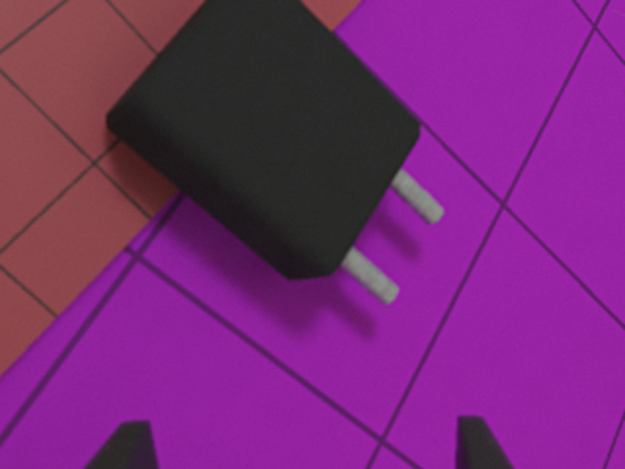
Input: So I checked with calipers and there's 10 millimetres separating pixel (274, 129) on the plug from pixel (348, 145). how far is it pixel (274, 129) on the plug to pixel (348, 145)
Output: From pixel (274, 129) on the plug to pixel (348, 145) it is 10 millimetres.
